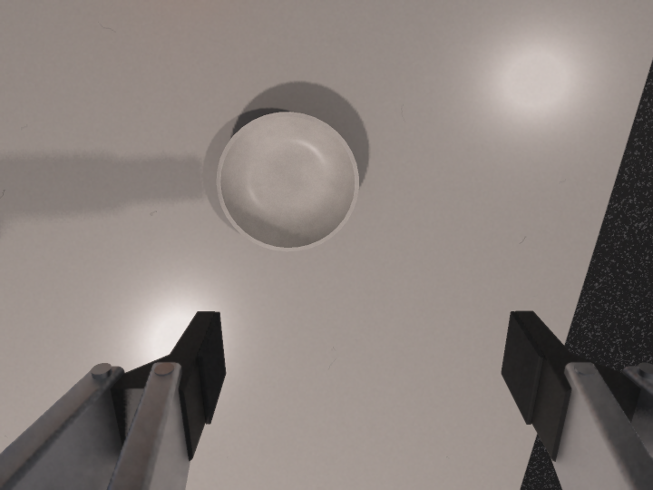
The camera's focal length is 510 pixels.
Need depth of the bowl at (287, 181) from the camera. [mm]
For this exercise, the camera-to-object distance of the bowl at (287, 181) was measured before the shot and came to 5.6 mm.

It looks closer to 369 mm, so I'd double-check that 5.6 mm.

